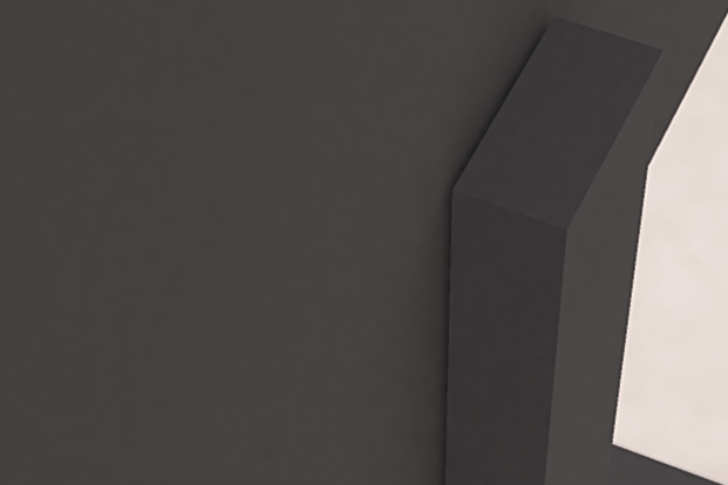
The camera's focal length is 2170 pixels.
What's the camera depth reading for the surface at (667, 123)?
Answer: 64.9 centimetres
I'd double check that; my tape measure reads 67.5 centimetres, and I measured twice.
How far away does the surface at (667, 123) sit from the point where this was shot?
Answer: 67.5 centimetres
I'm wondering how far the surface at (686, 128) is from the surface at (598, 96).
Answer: 39.6 centimetres
